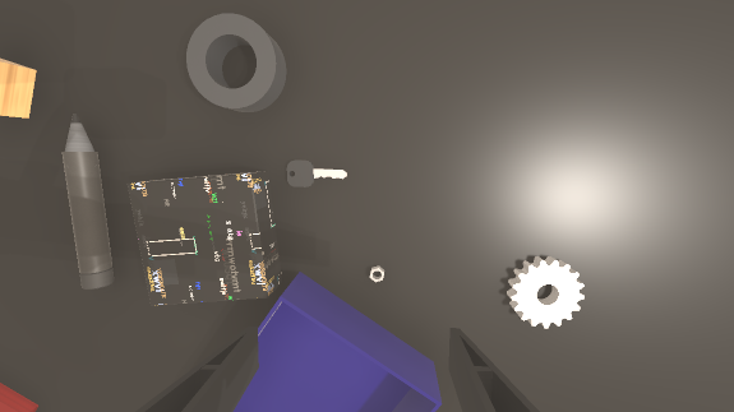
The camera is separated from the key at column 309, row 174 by 21.7 cm.
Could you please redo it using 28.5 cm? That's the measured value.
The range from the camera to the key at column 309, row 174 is 28.5 cm.
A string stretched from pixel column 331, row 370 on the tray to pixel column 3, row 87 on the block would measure 38.1 cm.
